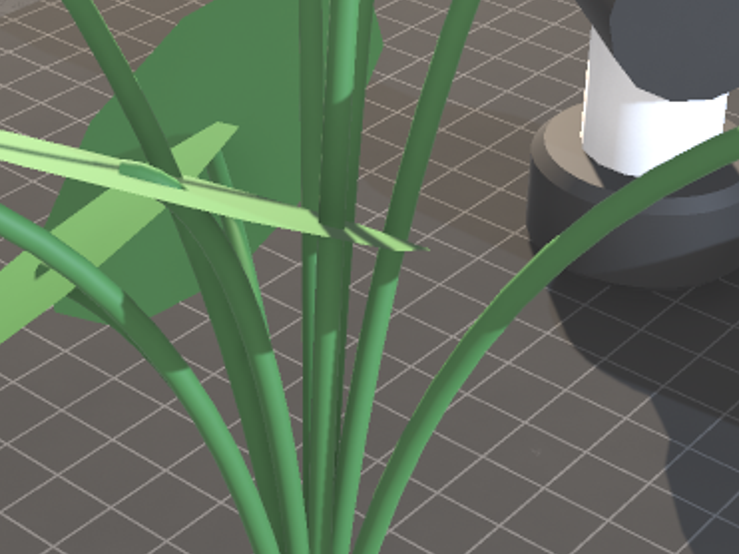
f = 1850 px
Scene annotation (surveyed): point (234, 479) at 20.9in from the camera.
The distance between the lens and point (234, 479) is 20.9in.
